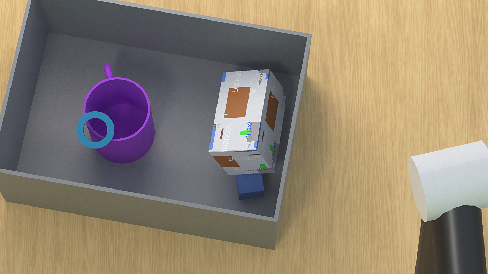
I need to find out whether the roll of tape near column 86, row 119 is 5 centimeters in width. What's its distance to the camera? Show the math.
Actual size ≈ 5.0 cm
Edge pixels: (82, 116), (108, 143)
Size in the image = √((108 - 82)² + (143 - 116)²) = 37 px
Focal length ≈ 1590 px
Distance = focal length · actual size / size in the image = 1590 · 5.0 / 37 = 214.9 cm
